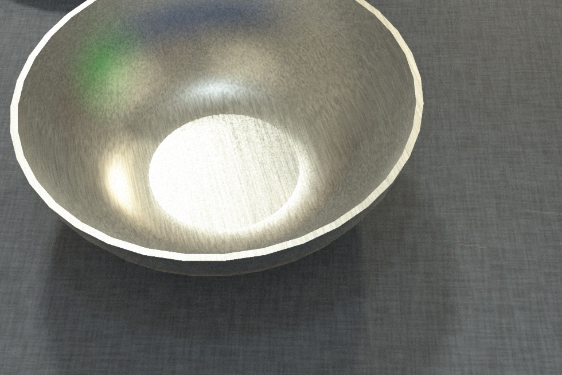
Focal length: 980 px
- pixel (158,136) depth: 0.462 meters
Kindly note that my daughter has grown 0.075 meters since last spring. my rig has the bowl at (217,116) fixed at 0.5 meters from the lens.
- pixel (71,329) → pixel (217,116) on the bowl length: 0.136 meters
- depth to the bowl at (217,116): 0.5 meters
